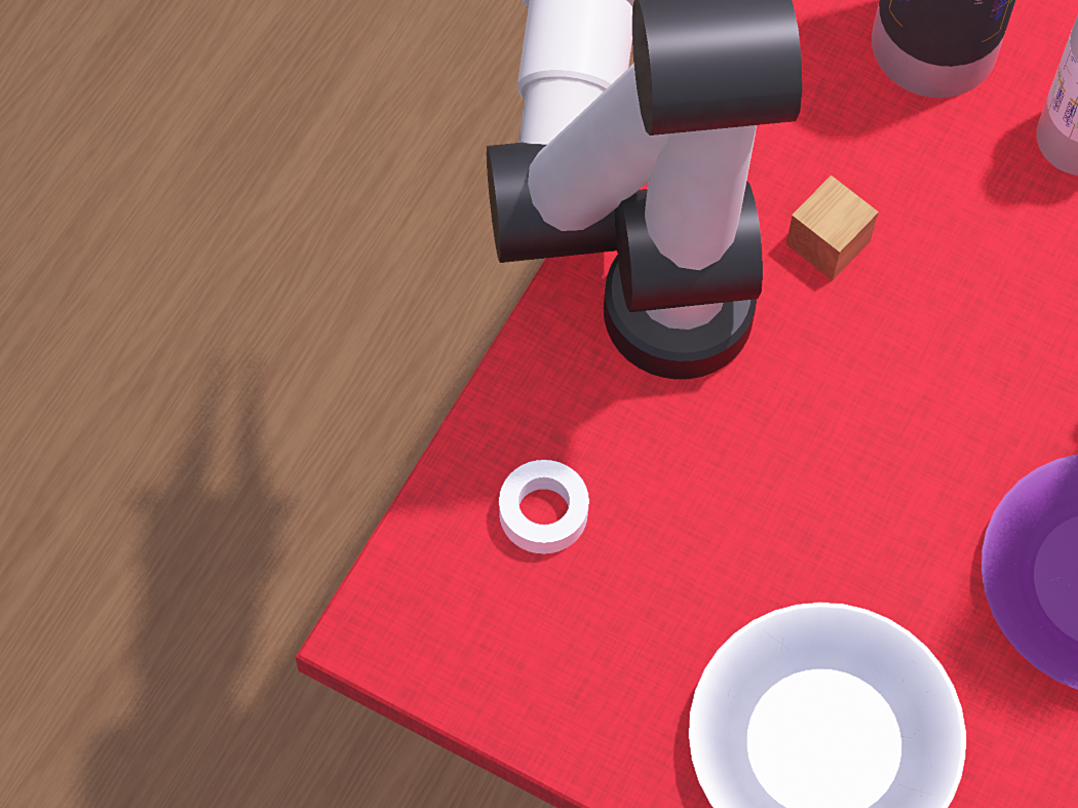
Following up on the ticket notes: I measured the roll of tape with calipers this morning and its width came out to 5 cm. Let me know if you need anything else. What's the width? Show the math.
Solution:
Actual size: about 5.0 cm, as given
No estimate is needed, so the answer is 5.0 cm.
